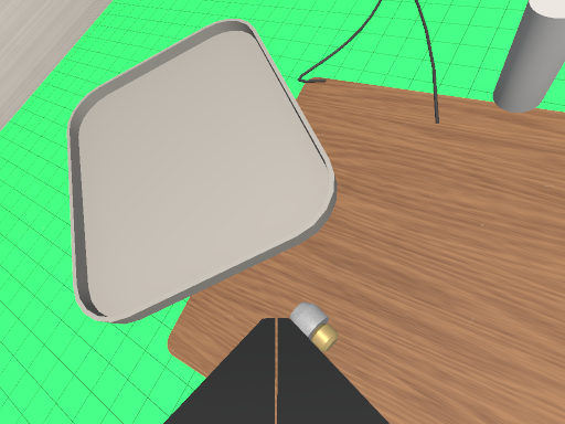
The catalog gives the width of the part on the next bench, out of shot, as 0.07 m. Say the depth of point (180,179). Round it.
~0.34 m
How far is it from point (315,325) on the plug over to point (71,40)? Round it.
~0.59 m
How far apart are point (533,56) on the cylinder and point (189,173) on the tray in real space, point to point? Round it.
~0.3 m
